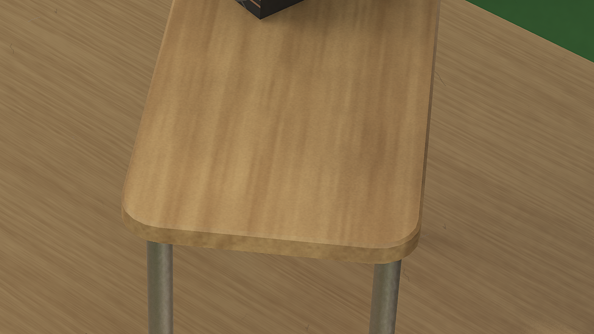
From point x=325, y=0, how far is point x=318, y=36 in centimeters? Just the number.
2
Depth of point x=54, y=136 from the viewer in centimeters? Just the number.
93.3
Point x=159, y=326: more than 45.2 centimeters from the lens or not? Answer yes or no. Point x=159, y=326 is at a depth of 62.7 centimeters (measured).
Yes.
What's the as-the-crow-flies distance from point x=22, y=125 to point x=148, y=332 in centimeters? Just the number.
32.6
